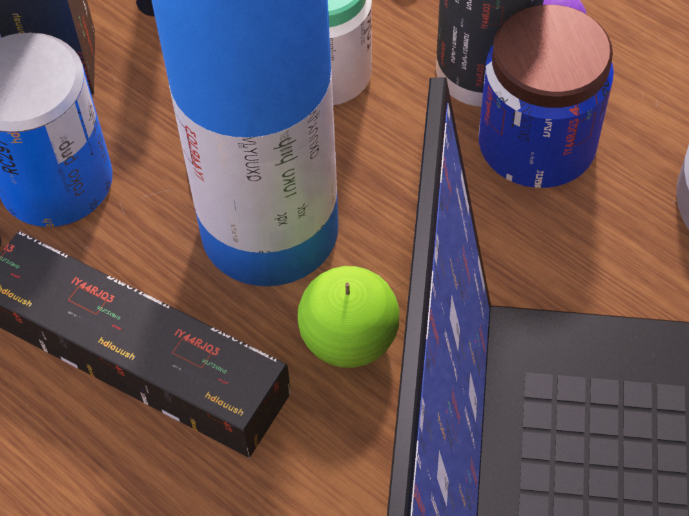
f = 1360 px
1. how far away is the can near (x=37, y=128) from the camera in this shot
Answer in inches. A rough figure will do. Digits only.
31
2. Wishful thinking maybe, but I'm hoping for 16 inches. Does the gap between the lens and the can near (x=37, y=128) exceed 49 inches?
Nope
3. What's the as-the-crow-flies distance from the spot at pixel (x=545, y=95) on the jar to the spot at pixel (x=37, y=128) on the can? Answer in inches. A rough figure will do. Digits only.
12
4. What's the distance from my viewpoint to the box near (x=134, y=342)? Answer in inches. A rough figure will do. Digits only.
31
